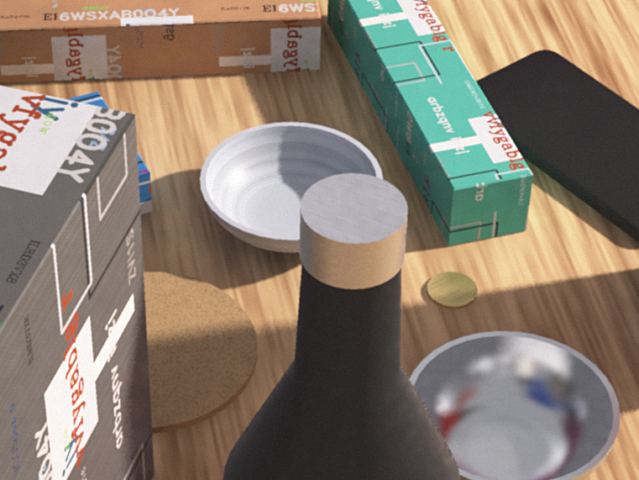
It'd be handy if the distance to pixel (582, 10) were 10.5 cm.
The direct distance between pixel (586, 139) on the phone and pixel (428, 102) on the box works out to 9.1 cm.
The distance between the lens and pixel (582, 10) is 115.1 cm.
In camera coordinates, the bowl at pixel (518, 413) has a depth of 90.5 cm.
